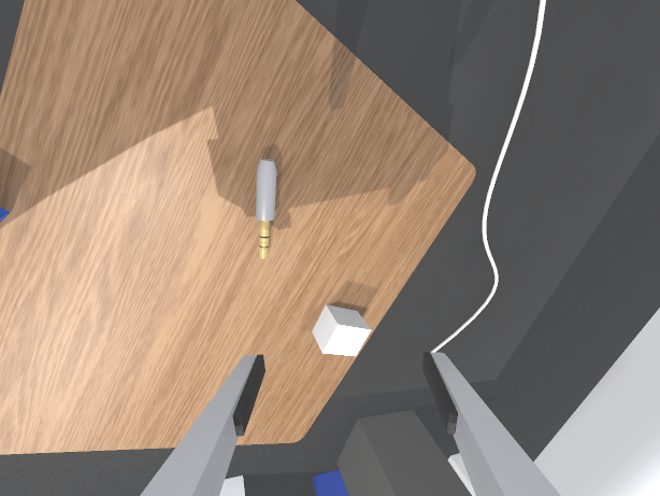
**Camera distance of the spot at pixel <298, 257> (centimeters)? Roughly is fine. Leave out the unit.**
22

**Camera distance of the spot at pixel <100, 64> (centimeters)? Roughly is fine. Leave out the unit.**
14

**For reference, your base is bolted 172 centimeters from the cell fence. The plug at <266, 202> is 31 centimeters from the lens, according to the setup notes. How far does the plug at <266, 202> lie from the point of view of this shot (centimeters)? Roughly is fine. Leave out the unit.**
31

